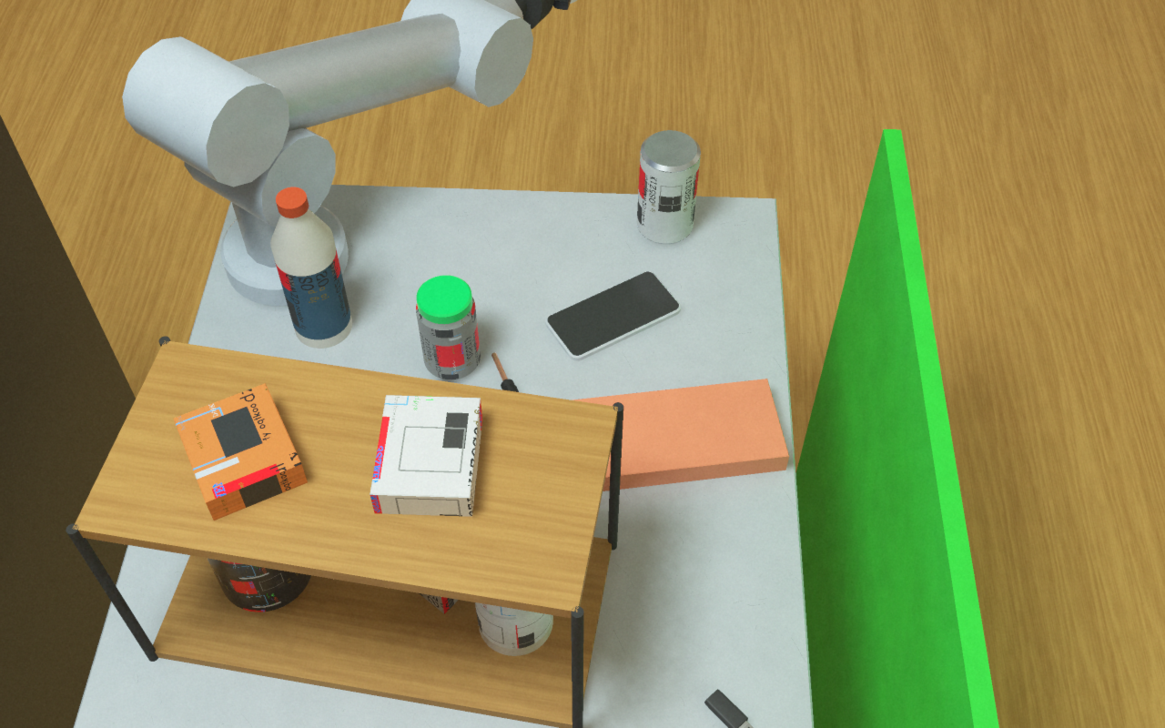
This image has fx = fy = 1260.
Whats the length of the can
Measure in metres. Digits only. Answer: 0.13
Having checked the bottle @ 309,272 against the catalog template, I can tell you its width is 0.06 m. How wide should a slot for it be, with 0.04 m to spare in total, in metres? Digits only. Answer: 0.1
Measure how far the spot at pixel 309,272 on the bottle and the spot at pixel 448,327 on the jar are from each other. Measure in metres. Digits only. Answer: 0.15
